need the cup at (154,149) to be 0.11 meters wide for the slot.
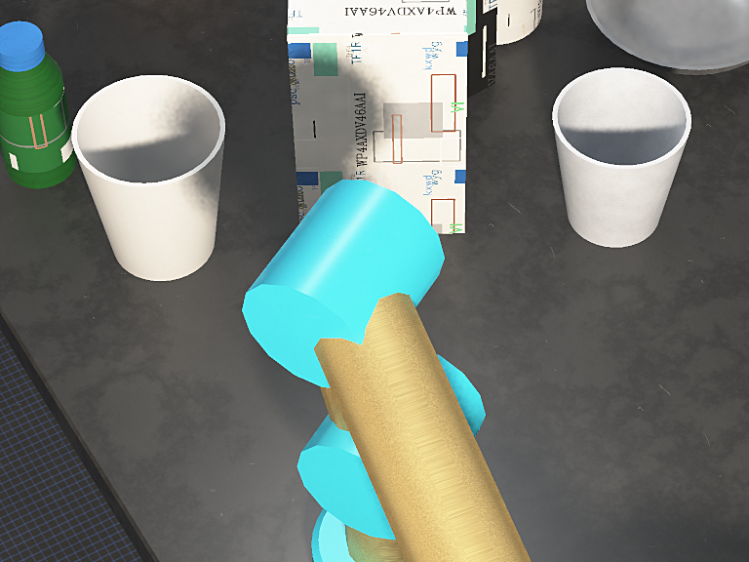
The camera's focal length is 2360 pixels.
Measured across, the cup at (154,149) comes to 0.08 meters.
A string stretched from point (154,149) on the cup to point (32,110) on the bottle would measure 0.08 meters.
